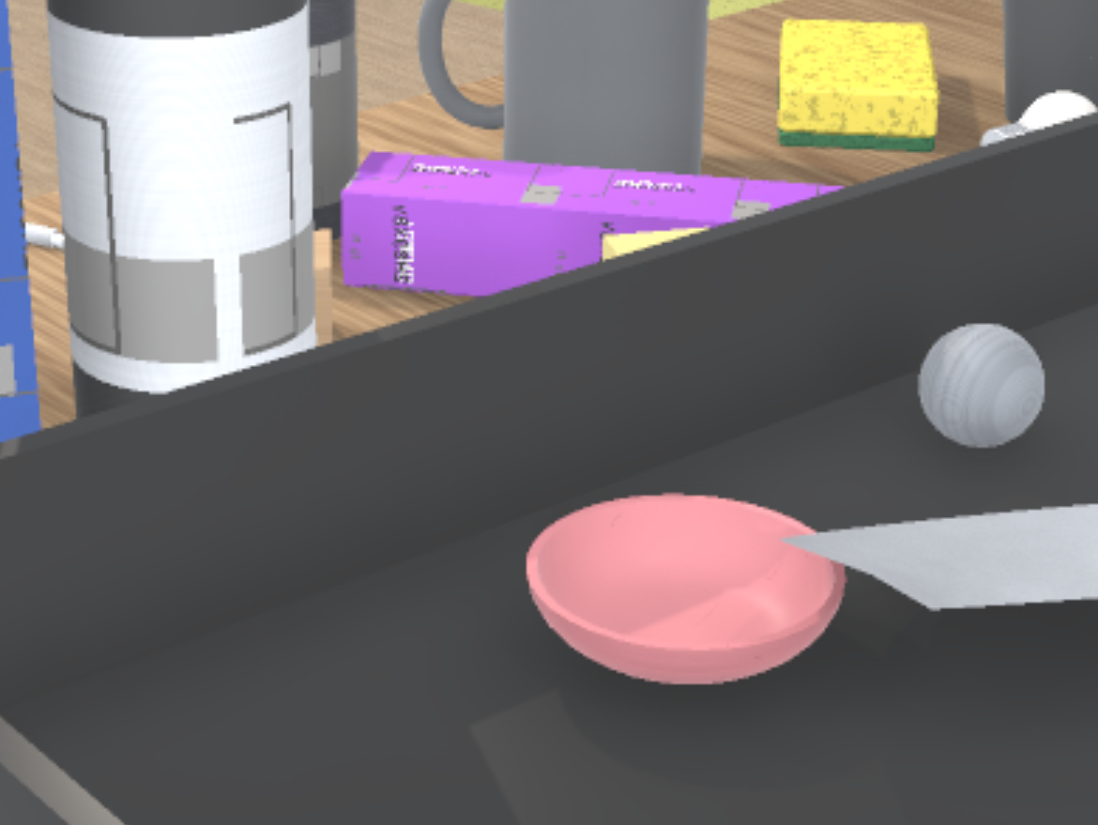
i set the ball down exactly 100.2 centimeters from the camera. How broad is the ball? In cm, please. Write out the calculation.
Distance from the camera = 100.2 cm (from the question)
Endpoints: (938, 428), (1025, 341)
Size in the image = sqrt((1025 - 938)**2 + (428 - 341)**2) = 123 px
Focal length ~ 2500 px
True size = distance from the camera * size in the image / focal length = 100.2 * 123 / 2500 = 4.9 cm
